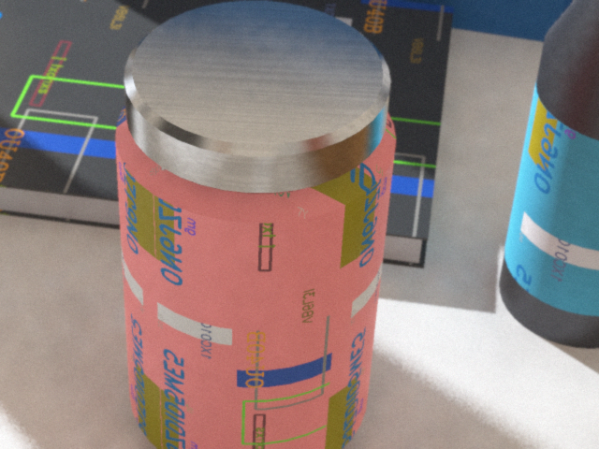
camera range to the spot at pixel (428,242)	19 inches.
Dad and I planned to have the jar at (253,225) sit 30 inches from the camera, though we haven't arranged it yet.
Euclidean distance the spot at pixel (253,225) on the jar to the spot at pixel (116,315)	5 inches.
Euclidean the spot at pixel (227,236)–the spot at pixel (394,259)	6 inches.
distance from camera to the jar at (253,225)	13 inches.
